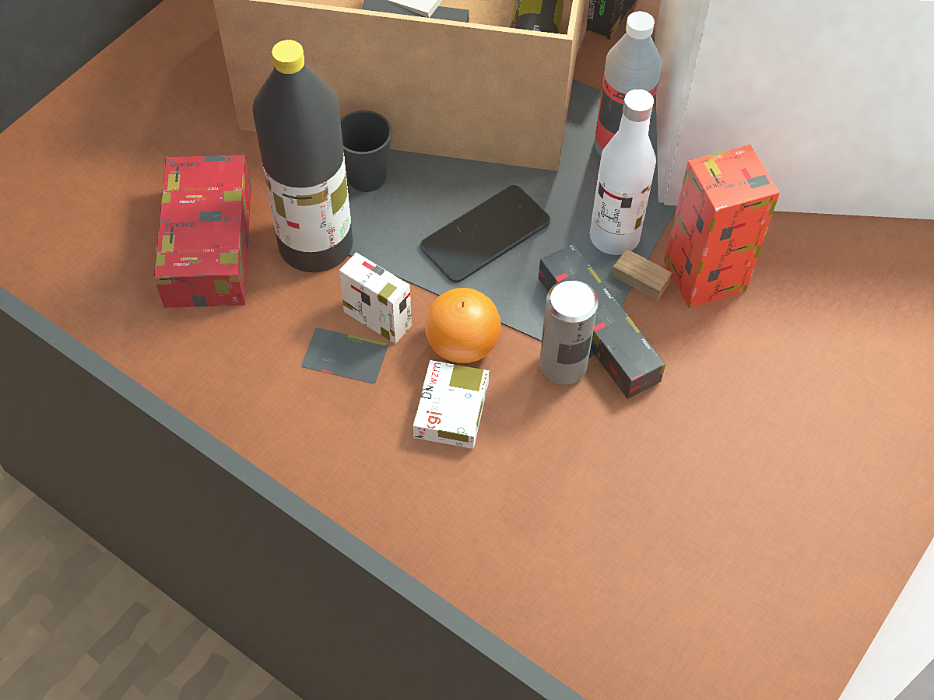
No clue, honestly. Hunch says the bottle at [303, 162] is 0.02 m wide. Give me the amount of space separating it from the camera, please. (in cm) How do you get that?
Physical size ≈ 8.5 cm
Edges: (262, 160), (343, 151)
Size in the image = √((343 − 262)² + (160 − 151)²) = 81 px
Focal length ≈ 1300 px
Depth = focal length × physical size ÷ size in the image = 1300 × 8.5 ÷ 81 = 136.4 cm
